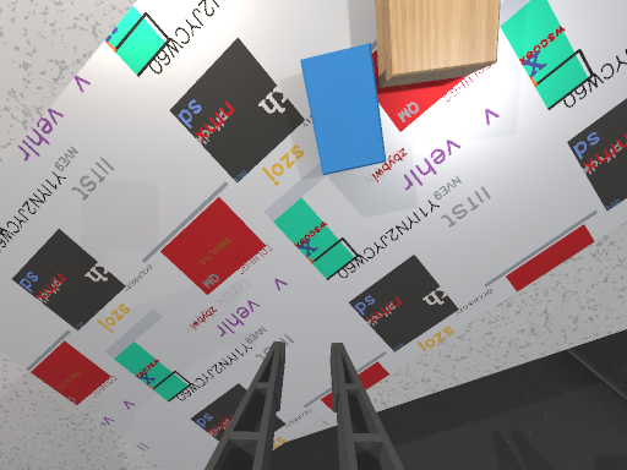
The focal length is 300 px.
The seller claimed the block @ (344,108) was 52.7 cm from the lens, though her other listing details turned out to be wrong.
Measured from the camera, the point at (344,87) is 16.3 cm away.
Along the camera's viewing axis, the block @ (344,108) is 16.6 cm out.
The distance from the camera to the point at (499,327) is 24.7 cm.
